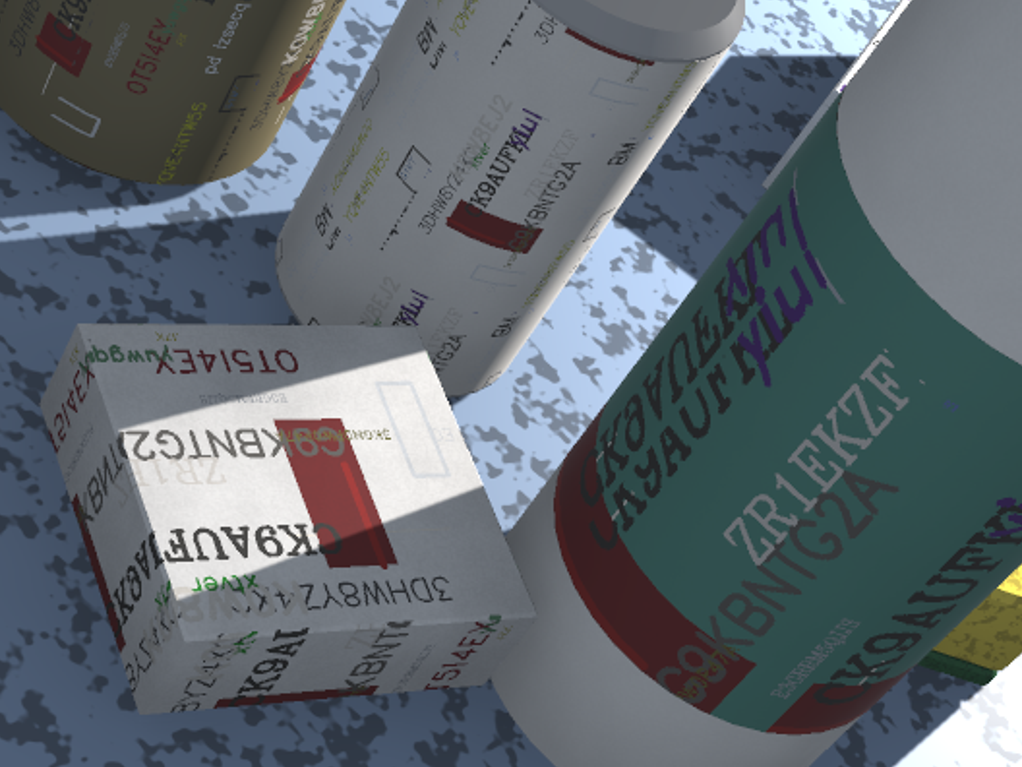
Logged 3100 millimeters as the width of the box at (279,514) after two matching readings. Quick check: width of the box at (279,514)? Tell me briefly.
It looks closer to 89 millimeters, so I'd double-check that 3100 millimeters.
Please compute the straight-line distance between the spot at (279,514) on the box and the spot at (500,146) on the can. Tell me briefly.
93 millimeters
